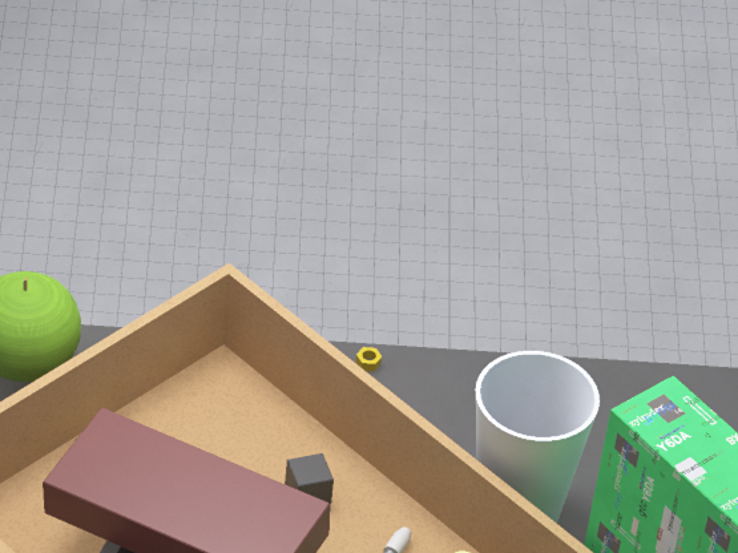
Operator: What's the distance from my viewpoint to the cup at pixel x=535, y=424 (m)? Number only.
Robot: 2.33
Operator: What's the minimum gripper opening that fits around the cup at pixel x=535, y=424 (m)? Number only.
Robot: 0.08
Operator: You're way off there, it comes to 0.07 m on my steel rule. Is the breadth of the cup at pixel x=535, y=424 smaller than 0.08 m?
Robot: Yes
